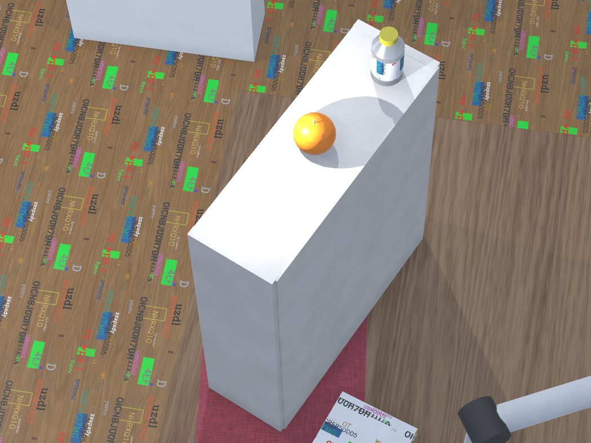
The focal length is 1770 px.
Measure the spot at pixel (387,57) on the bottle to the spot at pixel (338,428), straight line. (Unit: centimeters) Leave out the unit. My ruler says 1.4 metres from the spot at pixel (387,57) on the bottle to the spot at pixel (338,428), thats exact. 140
